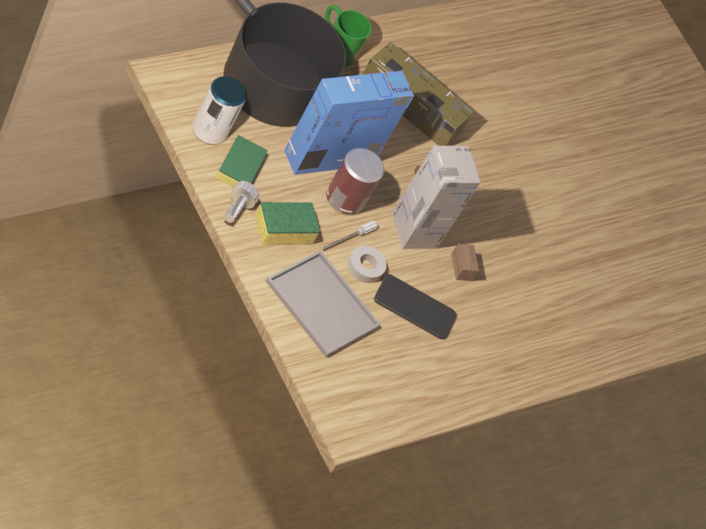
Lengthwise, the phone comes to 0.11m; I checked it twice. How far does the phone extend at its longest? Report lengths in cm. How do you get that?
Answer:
Actual span ≈ 11.0 cm (your figure)
No estimate is needed, so the answer is 11.0 cm.
